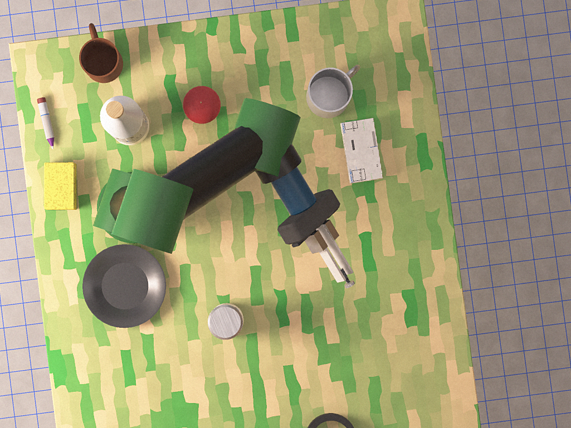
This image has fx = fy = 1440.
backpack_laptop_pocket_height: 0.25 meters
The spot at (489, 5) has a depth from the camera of 3.5 meters.
